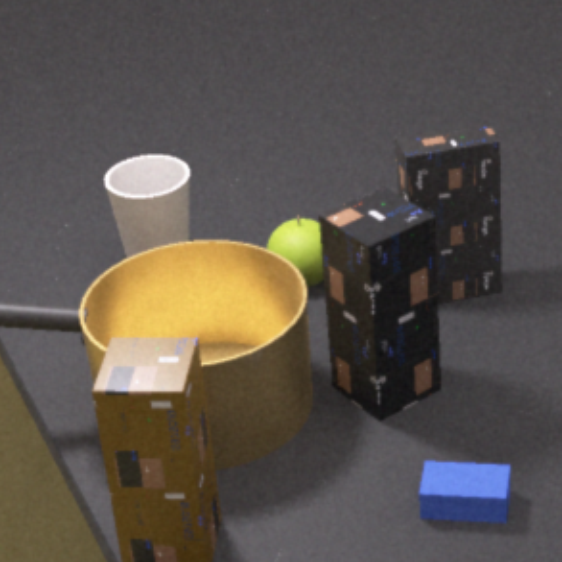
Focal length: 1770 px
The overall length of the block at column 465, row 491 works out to 0.07 m.
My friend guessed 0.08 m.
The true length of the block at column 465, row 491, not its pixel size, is 0.07 m.
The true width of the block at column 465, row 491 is 0.05 m.
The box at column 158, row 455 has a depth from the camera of 1.36 m.
